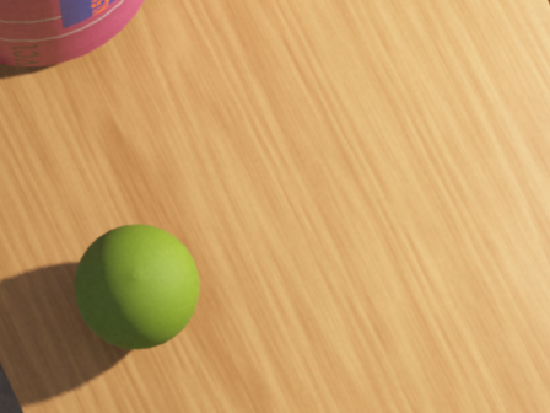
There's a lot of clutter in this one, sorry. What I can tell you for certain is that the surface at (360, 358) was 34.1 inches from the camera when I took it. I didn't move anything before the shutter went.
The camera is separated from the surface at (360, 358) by 34.1 inches.
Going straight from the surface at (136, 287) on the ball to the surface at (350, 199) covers 4.1 inches.
